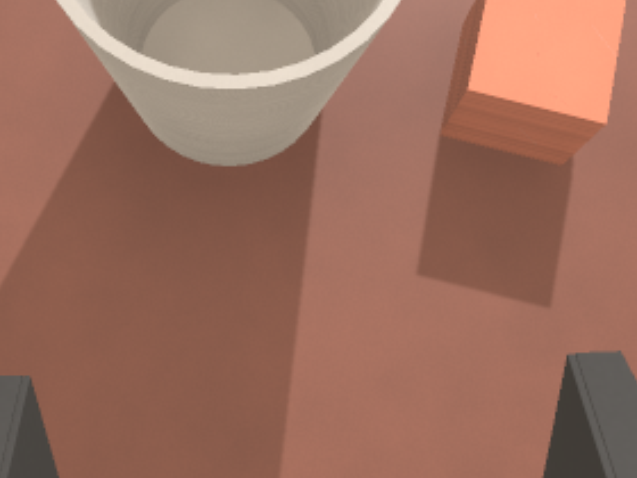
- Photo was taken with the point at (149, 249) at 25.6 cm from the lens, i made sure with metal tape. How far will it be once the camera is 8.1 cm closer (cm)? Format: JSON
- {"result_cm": 17.5}
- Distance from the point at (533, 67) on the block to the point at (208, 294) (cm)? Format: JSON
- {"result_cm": 9.6}
